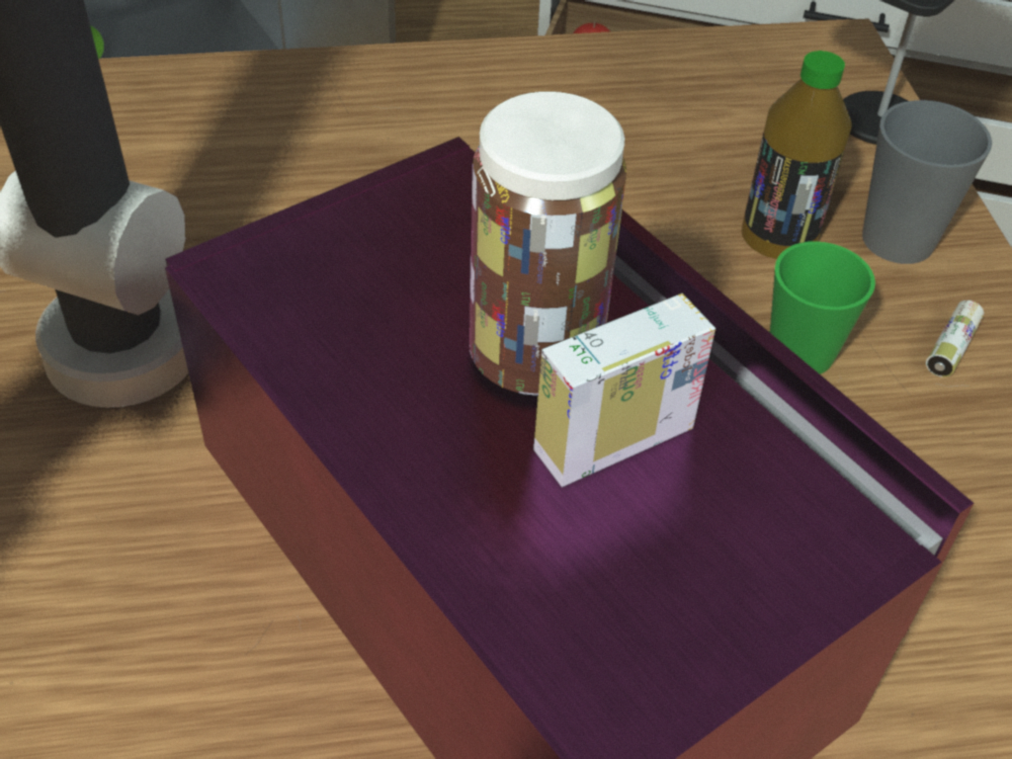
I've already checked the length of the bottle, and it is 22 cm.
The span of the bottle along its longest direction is 22 cm.
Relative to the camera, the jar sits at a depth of 75.5 cm.
